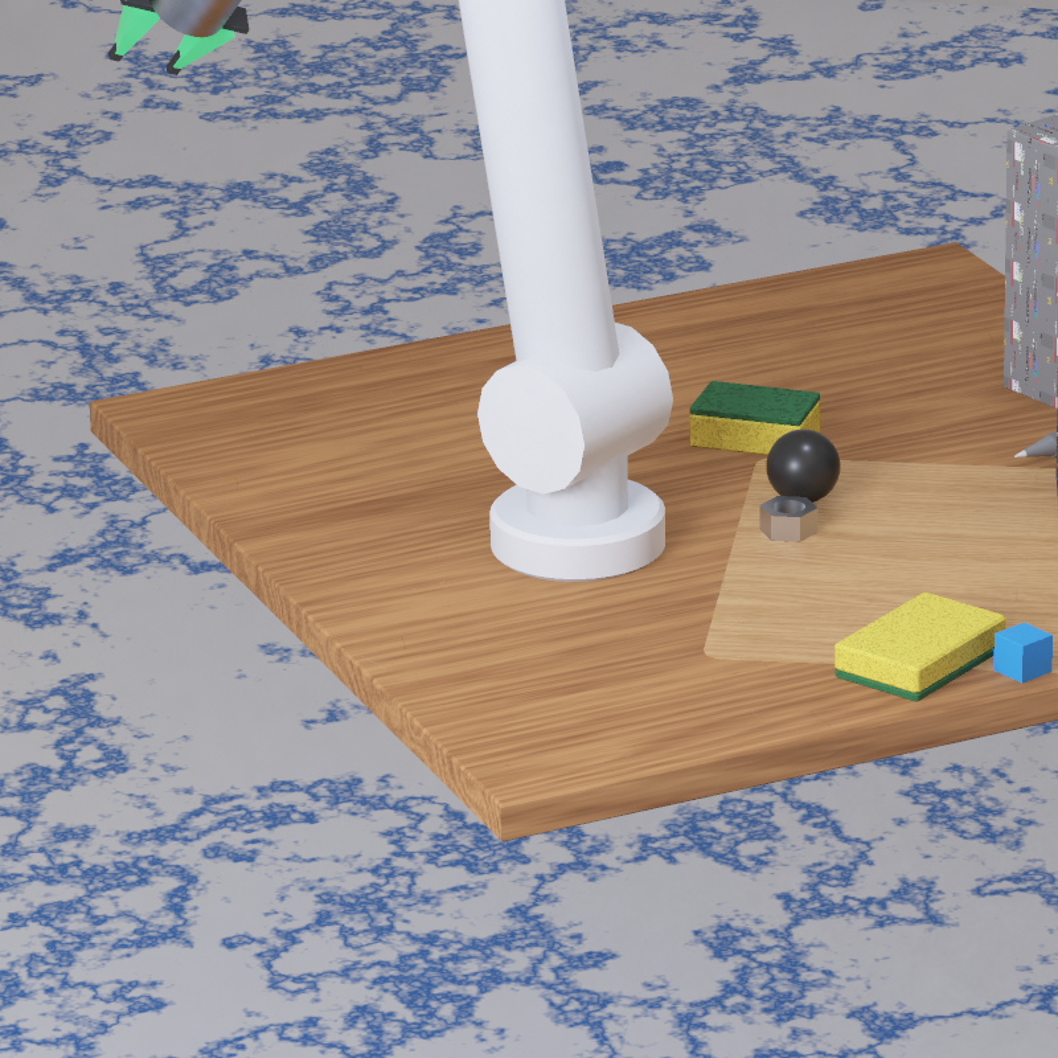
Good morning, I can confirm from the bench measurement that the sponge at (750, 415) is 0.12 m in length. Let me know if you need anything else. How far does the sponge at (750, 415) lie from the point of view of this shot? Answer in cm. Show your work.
True span = 12.0 cm (from the question)
Edges: (690, 412), (819, 426)
Apparent span = sqrt((819 - 690)^2 + (426 - 412)^2) = 130 px
Focal length: about 6180 px
Depth = focal length * true span / apparent span = 6180 * 12.0 / 130 = 570.5 cm
